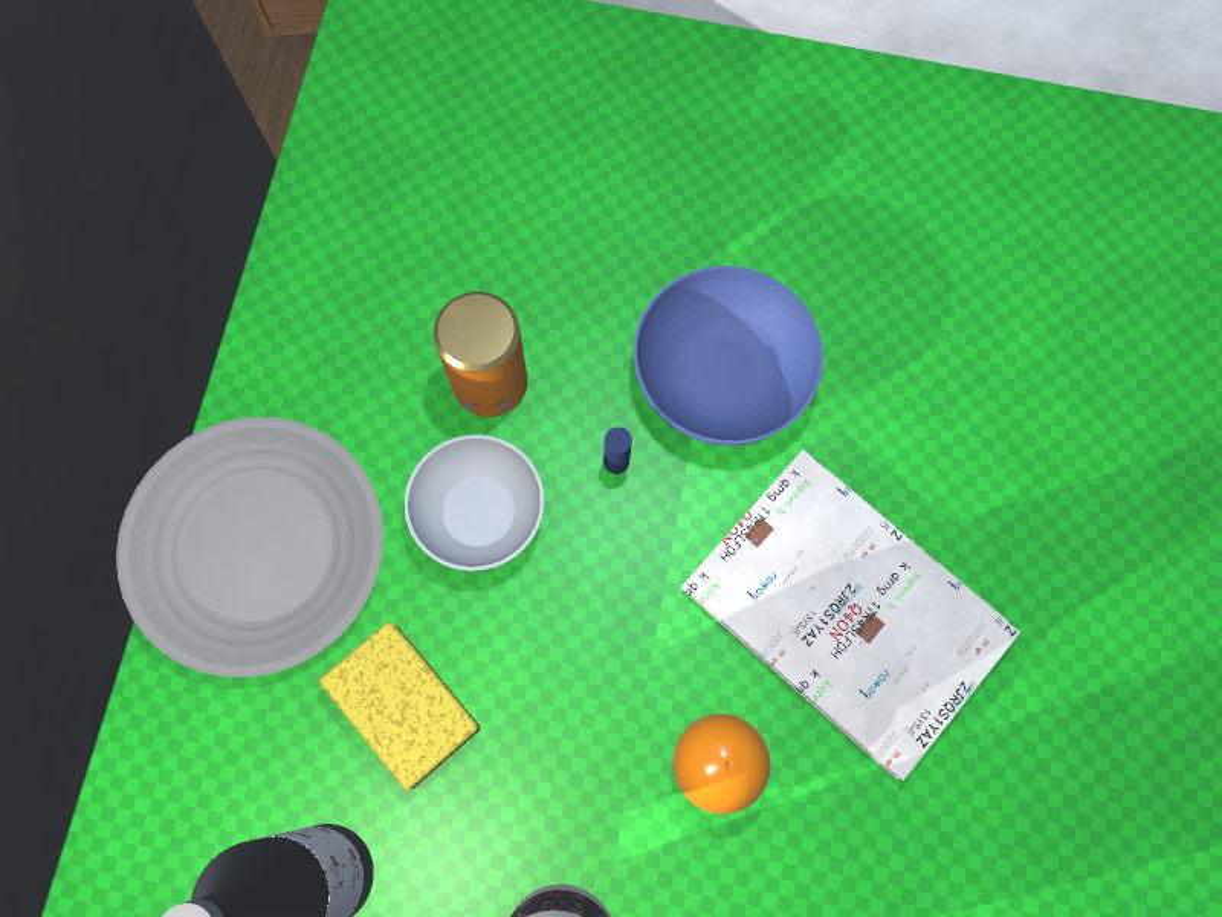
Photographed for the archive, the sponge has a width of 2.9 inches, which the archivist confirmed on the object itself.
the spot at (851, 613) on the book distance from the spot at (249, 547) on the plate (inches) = 19.7
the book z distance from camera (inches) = 35
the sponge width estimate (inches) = 2.9
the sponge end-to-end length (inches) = 4.4
